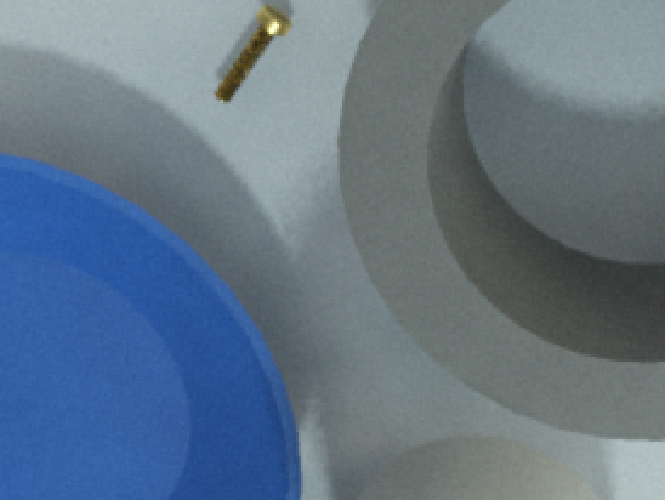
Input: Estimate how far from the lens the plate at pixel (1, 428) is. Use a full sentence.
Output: In camera coordinates, the plate at pixel (1, 428) has a depth of 0.377 metres.
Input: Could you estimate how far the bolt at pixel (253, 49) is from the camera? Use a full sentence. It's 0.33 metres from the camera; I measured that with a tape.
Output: The camera sees the bolt at pixel (253, 49) at a depth of 0.33 metres.
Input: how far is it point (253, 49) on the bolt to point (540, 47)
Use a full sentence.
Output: Measured in 3D, the distance from point (253, 49) on the bolt to point (540, 47) is 0.061 metres.
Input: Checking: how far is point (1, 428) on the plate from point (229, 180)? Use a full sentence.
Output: Going straight from point (1, 428) on the plate to point (229, 180) covers 0.088 metres.
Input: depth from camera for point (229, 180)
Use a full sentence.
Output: Relative to the camera, point (229, 180) sits at a depth of 0.349 metres.
